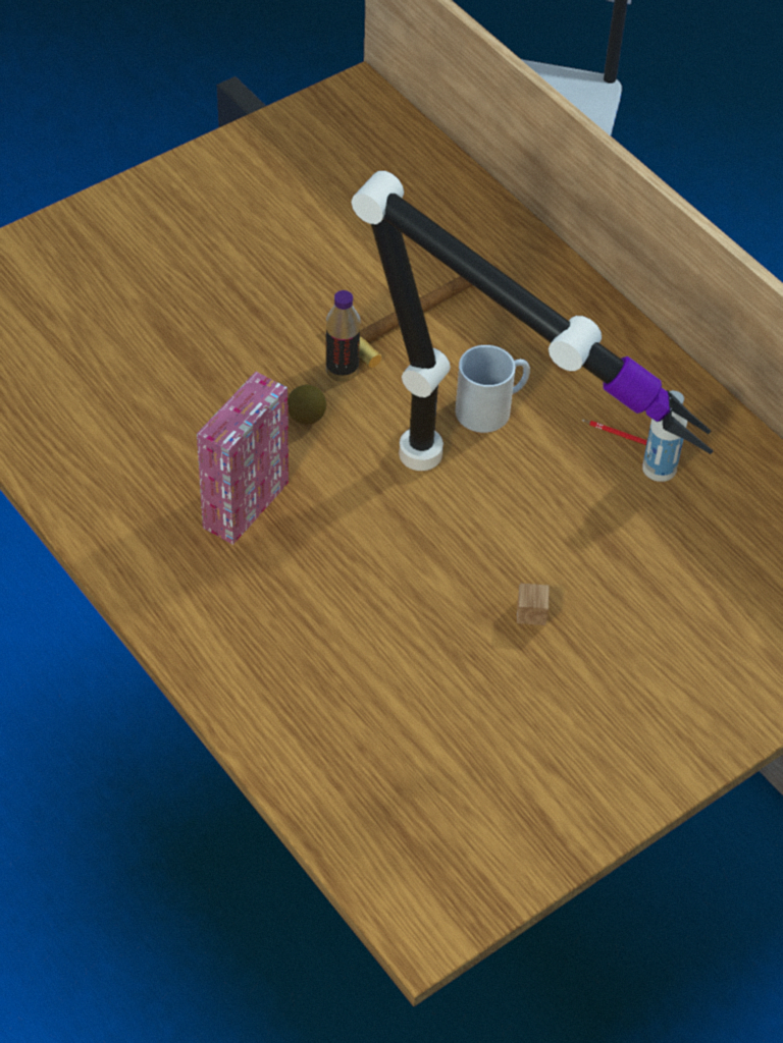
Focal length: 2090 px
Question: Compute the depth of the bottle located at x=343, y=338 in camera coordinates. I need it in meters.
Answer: 3.35

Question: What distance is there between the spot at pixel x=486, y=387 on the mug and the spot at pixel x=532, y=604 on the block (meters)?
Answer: 0.38

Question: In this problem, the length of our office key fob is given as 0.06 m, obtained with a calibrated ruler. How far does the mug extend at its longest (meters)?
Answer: 0.14

